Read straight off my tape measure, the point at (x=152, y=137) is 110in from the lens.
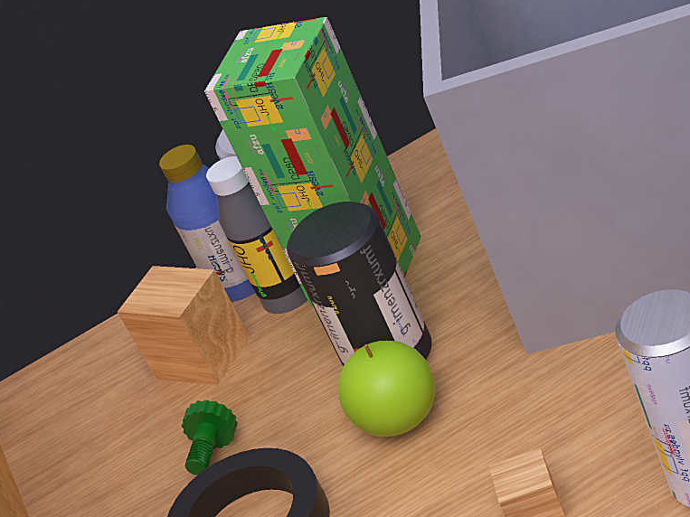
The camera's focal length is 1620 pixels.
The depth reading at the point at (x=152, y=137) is 110in.
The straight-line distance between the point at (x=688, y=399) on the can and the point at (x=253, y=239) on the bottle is 16in.
